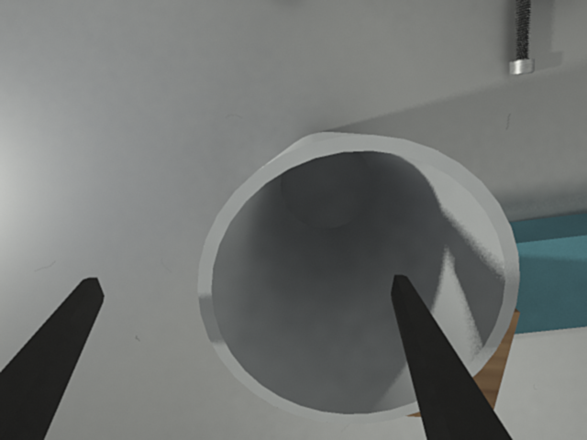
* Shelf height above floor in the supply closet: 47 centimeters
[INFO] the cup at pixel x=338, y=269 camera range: 16.1 centimeters
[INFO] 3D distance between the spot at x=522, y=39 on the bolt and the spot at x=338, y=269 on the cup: 12 centimeters
